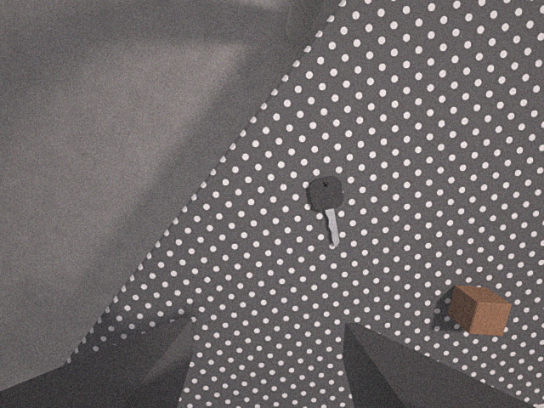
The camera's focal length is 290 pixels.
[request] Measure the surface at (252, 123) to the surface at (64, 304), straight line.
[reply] around 144.8 centimeters
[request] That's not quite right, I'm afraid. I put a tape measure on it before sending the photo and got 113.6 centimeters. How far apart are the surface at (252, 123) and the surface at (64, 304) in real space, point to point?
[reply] 113.6 centimeters
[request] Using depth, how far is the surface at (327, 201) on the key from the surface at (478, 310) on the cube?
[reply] around 10.1 centimeters
